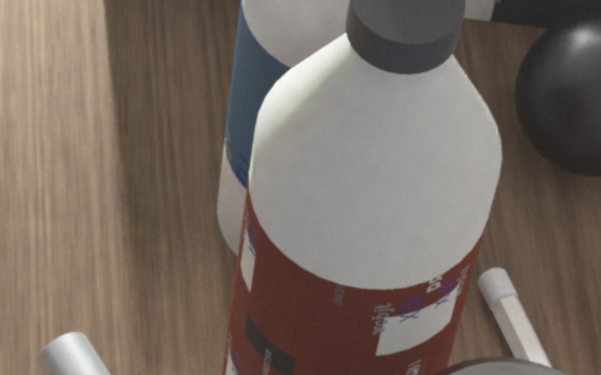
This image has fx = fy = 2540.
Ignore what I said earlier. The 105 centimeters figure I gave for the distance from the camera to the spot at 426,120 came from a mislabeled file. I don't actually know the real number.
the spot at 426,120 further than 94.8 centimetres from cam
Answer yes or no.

No

